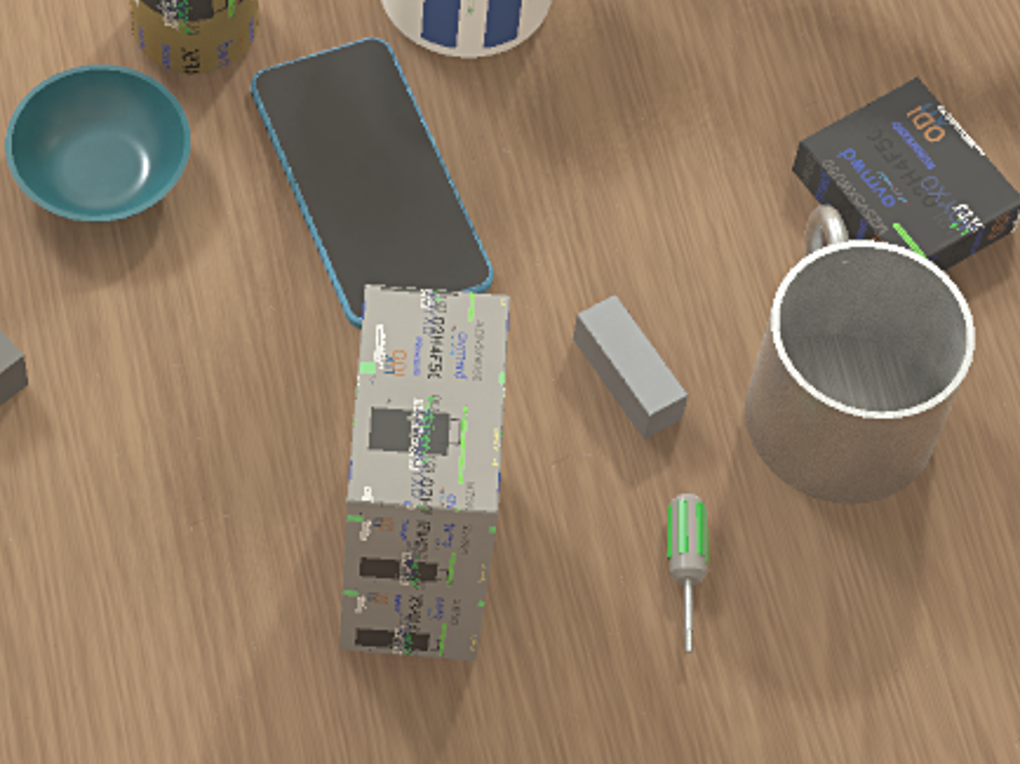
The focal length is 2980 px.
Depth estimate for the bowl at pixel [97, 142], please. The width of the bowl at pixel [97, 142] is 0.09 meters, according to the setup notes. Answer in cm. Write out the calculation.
Physical span ~ 9.0 cm, as given
Edge pixels: (5, 143), (189, 143)
Apparent span = 189 - 5 = 184 px
Depth = focal length * physical span / apparent span = 2980 * 9.0 / 184 = 145.8 cm
